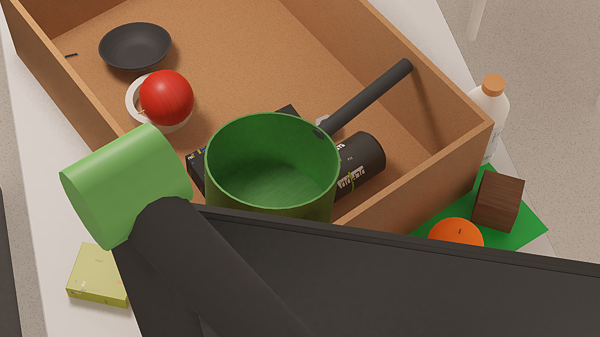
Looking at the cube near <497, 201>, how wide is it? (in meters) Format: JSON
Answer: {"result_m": 0.06}
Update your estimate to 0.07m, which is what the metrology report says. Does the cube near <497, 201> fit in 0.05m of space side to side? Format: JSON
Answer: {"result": false}
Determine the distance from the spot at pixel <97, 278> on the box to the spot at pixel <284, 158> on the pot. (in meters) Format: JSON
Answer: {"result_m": 0.35}
